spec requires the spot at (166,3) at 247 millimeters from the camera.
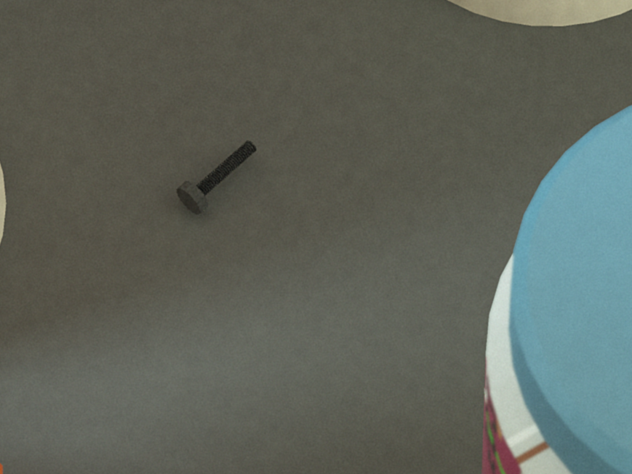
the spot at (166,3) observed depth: 520 millimeters
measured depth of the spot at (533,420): 310 millimeters
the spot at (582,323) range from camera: 299 millimeters
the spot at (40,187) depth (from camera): 496 millimeters
